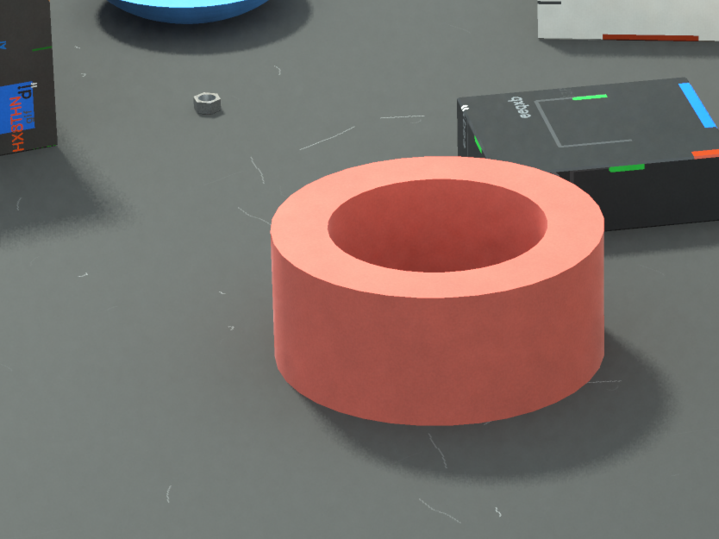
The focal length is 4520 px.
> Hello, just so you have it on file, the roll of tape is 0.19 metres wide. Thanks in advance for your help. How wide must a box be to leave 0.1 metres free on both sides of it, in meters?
0.39 metres.
